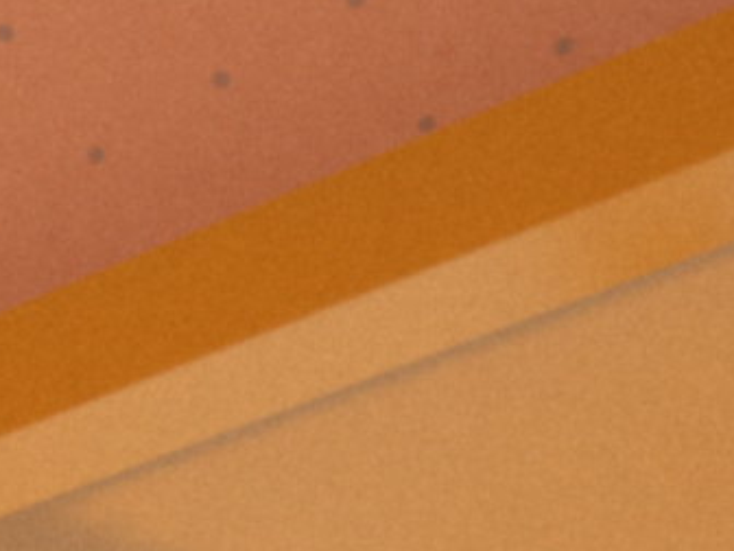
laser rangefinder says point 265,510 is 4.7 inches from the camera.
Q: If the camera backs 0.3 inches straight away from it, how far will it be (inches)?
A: Going by the figure you gave, it's 5 inches.
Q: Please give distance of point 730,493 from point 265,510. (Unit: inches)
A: 2 inches
